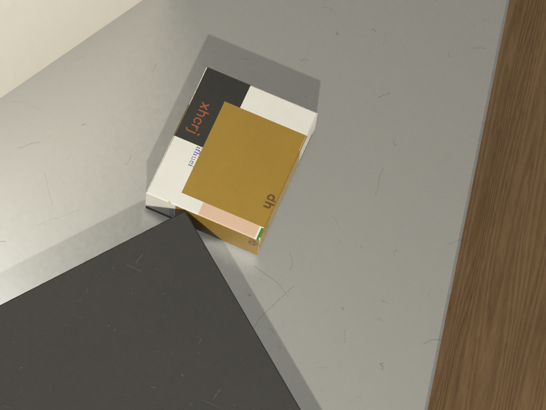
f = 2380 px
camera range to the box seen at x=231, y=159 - 1.45 metres
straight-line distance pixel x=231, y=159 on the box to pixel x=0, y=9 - 0.17 metres
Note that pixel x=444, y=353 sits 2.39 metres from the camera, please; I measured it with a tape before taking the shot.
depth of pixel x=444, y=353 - 2.39 metres
